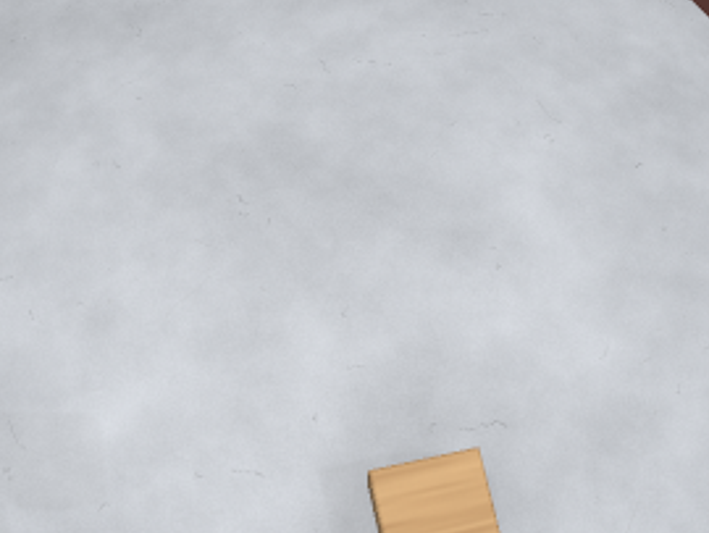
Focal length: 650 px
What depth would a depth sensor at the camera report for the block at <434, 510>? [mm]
~159mm

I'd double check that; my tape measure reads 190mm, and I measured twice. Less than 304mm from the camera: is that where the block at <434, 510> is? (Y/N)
Y

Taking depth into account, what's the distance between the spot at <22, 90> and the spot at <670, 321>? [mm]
~345mm

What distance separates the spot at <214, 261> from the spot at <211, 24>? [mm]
~143mm

